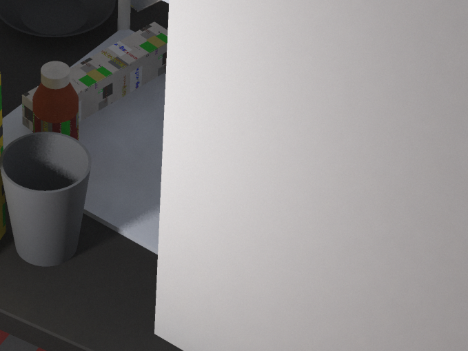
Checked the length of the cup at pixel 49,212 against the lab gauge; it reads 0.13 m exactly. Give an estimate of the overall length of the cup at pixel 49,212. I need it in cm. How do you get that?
Real size ≈ 13.0 cm, as given
Answer: 13.0 cm
